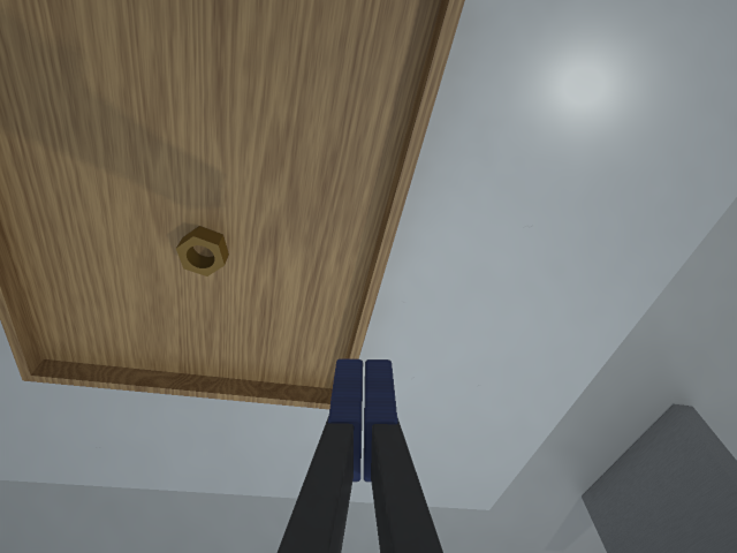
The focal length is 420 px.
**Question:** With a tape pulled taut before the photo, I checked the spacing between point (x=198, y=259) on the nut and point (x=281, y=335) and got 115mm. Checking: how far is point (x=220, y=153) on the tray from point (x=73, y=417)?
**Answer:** about 386mm

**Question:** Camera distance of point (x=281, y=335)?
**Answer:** about 427mm

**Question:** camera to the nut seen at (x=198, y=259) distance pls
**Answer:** about 360mm

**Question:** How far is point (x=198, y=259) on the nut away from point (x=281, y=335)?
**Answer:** 115mm

